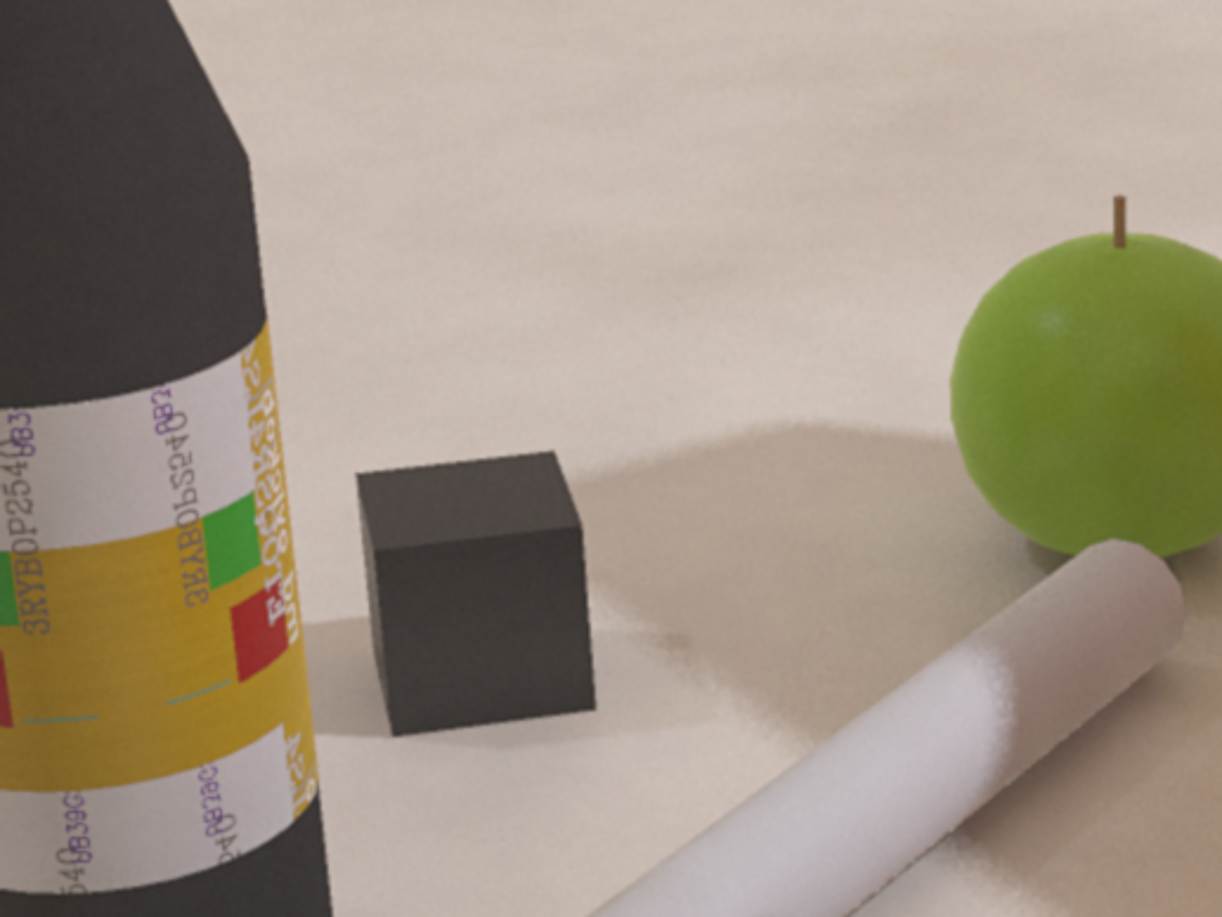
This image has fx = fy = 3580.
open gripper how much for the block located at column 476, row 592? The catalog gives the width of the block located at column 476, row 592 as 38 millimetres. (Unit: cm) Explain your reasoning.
Actual size = 3.8 cm, as given
So the width is 3.8 cm.
